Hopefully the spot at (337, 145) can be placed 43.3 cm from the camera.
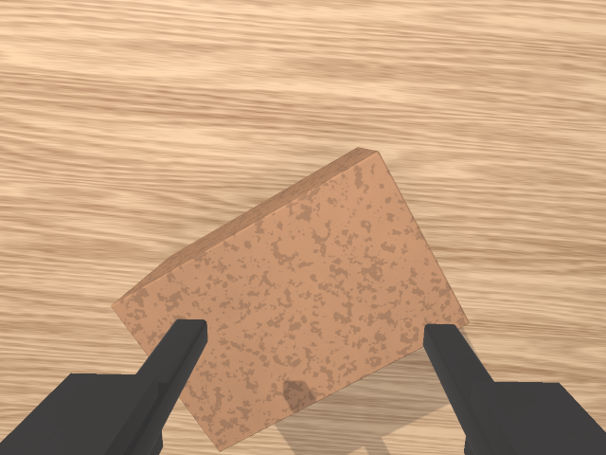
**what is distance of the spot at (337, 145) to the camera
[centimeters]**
26.7

